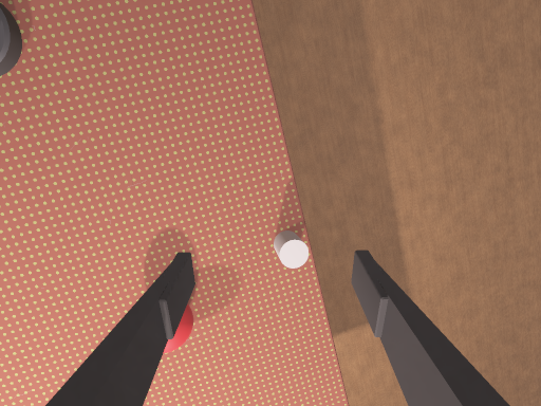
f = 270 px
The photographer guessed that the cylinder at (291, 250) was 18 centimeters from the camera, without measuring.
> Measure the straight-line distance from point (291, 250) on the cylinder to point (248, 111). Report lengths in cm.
Estimated: 18.7 centimeters.
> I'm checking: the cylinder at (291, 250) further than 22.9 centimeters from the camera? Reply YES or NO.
YES
